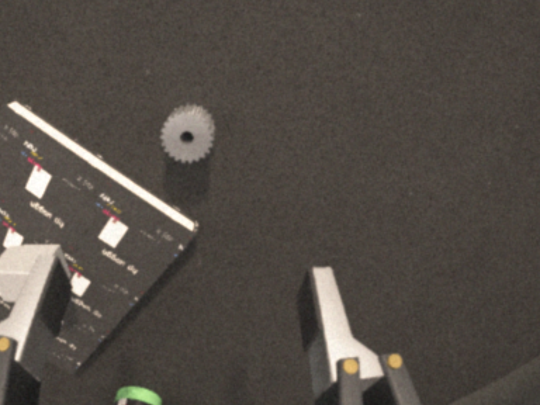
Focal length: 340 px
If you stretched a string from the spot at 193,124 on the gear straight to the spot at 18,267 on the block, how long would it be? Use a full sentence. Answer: Going straight from the spot at 193,124 on the gear to the spot at 18,267 on the block covers 14.3 cm.
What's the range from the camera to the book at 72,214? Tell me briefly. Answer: The depth at the book at 72,214 is 18.9 cm.
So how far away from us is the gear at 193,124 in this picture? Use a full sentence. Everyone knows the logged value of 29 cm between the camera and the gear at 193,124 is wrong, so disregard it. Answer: Along the camera's viewing axis, the gear at 193,124 is 16.6 cm out.
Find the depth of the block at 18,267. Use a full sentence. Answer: In camera coordinates, the block at 18,267 has a depth of 17 cm.
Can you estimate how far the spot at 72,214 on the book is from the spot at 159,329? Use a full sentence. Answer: In the real scene, the spot at 72,214 on the book and the spot at 159,329 are separated by 12.8 cm, point to point.
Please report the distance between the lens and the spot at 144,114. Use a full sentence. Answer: The camera is separated from the spot at 144,114 by 18.3 cm.
